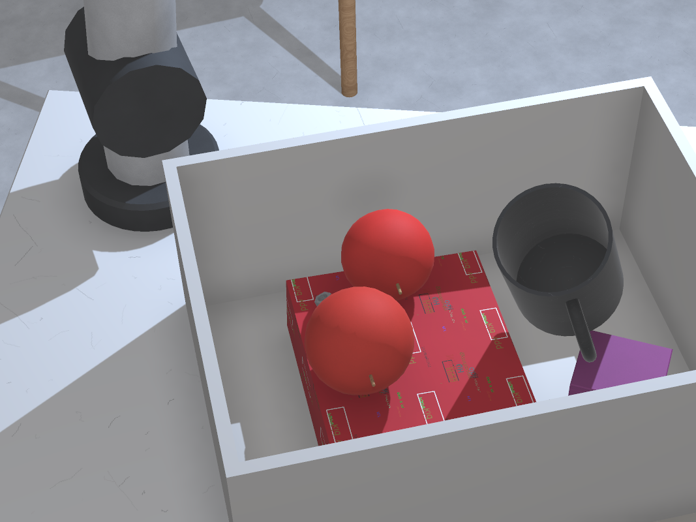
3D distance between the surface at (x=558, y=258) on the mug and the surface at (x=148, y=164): 38.2 cm.
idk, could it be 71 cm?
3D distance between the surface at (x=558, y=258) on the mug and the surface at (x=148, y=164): 38.2 cm.
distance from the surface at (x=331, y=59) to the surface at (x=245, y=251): 140.1 cm.
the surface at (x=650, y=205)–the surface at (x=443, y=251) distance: 18.2 cm.
